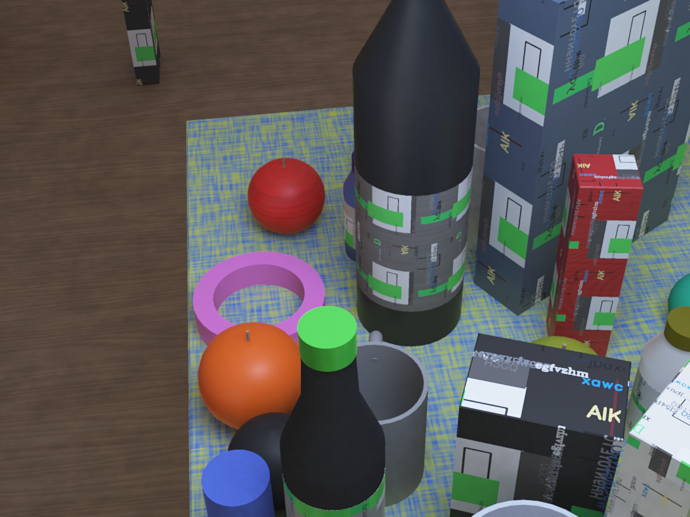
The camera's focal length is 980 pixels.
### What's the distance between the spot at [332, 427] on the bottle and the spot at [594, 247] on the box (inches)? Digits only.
11.1

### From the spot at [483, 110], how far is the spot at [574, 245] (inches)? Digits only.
7.9

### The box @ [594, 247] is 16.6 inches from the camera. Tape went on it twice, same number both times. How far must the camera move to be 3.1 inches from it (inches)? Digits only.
13.5

